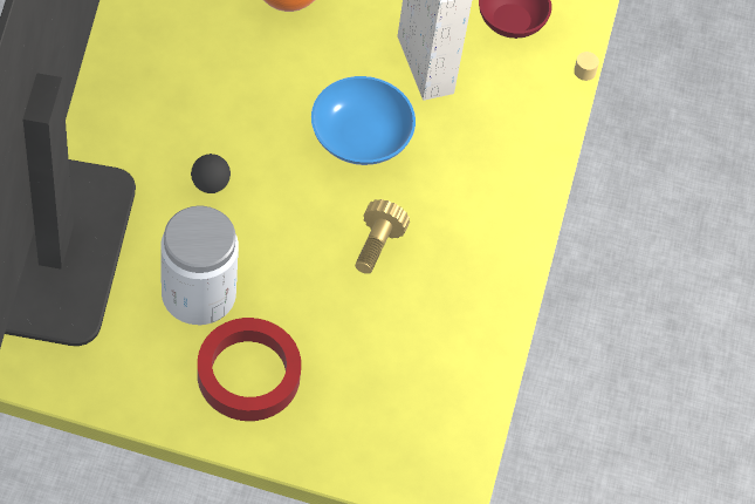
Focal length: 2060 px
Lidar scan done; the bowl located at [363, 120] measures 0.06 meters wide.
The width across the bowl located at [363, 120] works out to 0.06 meters.
